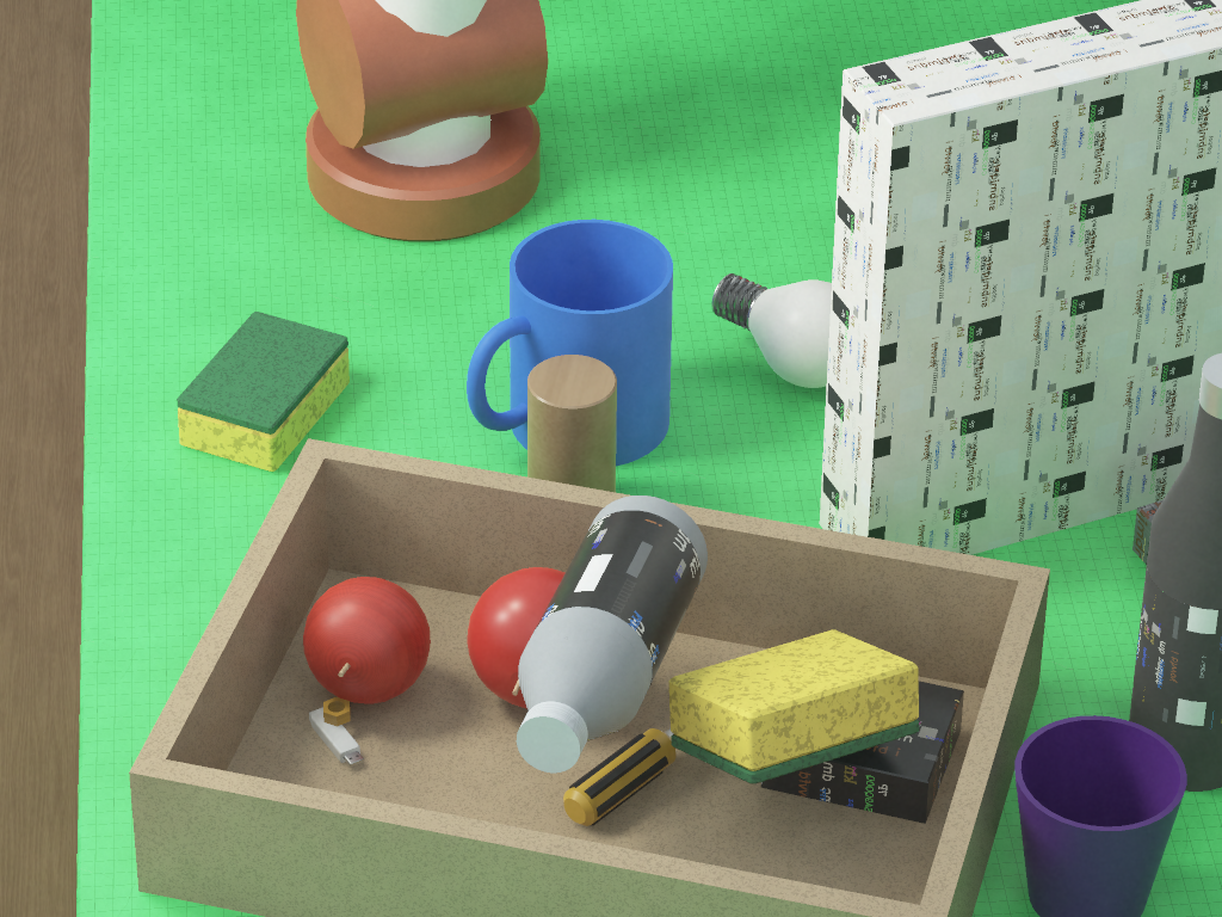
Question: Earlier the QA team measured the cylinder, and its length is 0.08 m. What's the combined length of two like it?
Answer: 0.16 m

